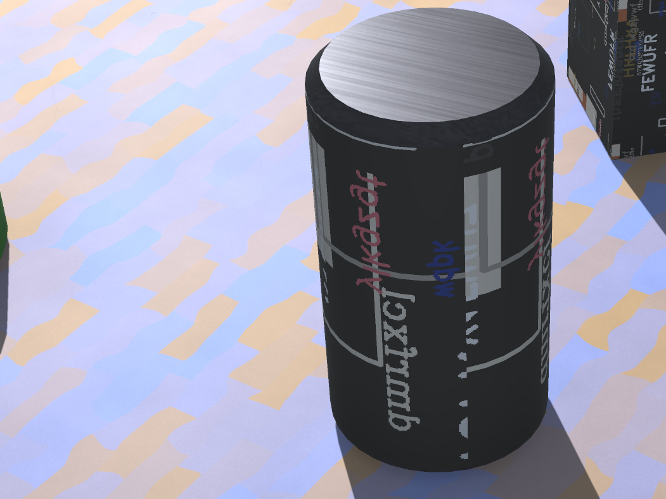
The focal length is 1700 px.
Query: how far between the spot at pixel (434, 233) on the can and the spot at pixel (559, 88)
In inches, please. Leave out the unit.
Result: 9.3
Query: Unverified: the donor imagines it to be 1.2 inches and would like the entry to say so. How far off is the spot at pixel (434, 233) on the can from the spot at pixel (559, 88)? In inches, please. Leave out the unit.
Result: 9.3
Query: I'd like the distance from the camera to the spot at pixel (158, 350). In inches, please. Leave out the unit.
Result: 21.6
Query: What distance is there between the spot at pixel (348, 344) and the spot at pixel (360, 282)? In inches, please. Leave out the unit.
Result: 1.1
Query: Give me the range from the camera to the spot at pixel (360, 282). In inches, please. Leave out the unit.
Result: 18.1
